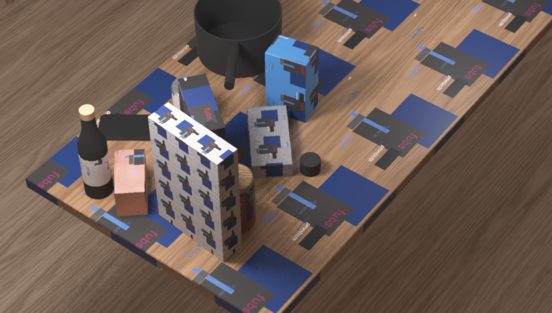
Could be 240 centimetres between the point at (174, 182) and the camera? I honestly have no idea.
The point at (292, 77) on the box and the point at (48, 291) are 108 centimetres apart.
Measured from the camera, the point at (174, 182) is 254 centimetres away.
